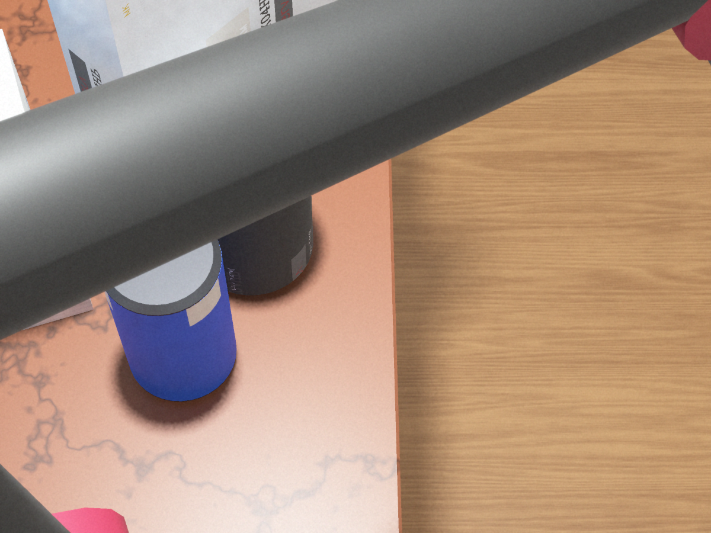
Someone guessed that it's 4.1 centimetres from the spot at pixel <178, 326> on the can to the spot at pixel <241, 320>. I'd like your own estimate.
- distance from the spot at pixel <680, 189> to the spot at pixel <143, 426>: 111.3 centimetres.
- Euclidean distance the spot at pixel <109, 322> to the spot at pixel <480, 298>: 88.5 centimetres.
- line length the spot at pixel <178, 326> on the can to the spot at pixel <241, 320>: 11.9 centimetres.
